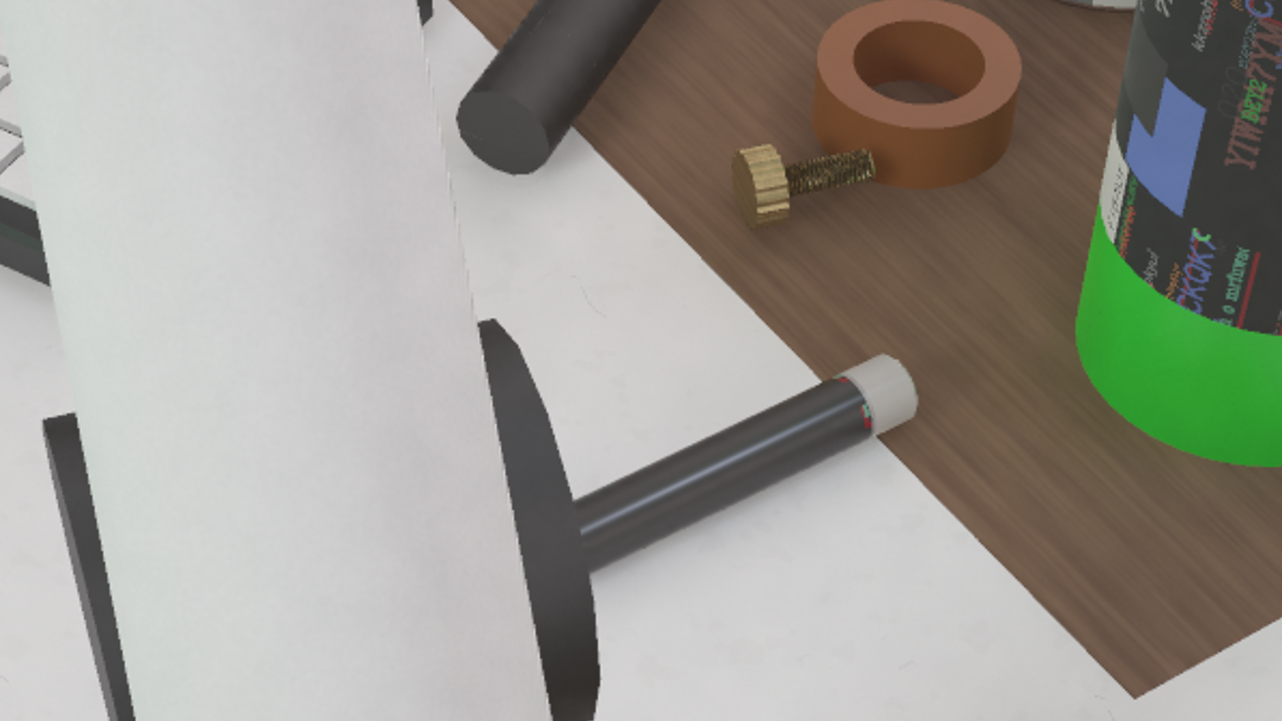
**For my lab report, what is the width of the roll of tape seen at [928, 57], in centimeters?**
4.8 centimeters

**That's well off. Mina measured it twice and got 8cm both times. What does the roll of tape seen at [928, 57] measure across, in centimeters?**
8 centimeters

